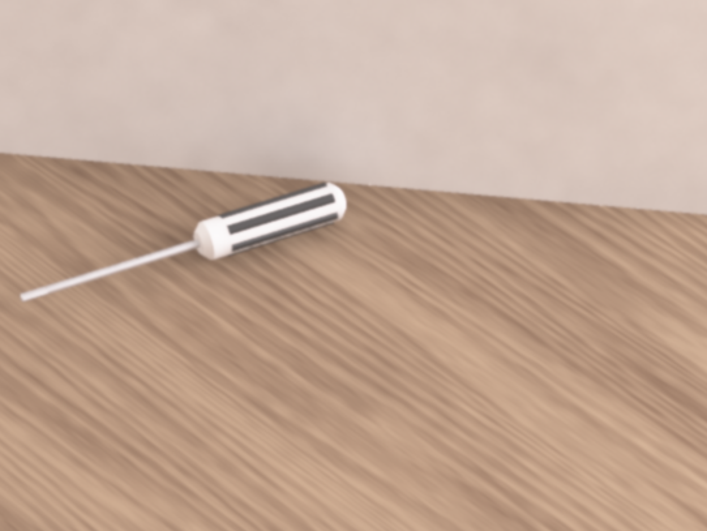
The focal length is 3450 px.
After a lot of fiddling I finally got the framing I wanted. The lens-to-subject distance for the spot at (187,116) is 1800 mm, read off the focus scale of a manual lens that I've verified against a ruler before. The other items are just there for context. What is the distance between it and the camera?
1800 mm
